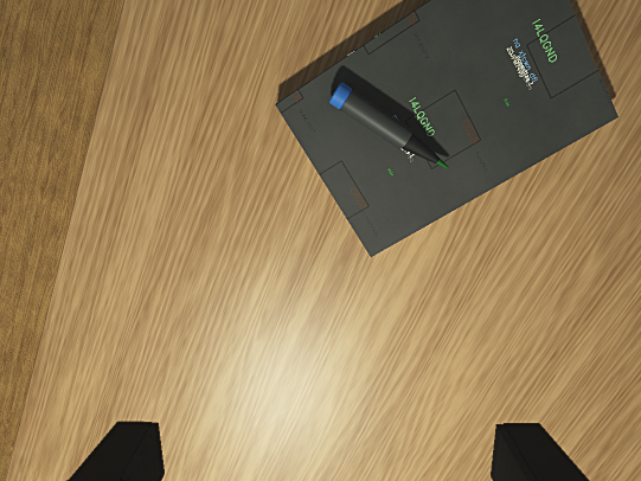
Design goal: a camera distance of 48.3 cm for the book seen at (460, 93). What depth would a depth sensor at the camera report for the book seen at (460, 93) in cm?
~35.7 cm.
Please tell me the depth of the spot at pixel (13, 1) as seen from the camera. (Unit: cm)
~98.5 cm.
